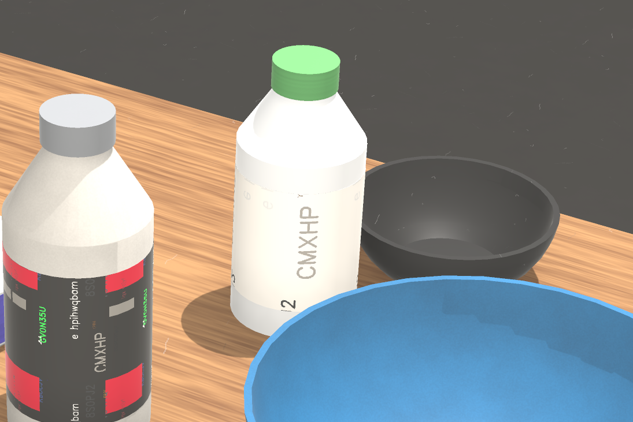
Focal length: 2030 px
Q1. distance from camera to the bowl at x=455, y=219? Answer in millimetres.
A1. 1014 millimeters.

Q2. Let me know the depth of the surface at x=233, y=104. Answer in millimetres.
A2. 2572 millimeters.

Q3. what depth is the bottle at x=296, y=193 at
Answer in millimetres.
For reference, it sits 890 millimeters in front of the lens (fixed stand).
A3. 890 millimeters.

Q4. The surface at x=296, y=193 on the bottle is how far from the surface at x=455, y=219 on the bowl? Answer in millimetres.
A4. 144 millimeters.

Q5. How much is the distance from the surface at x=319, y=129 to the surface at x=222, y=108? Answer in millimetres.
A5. 1671 millimeters.

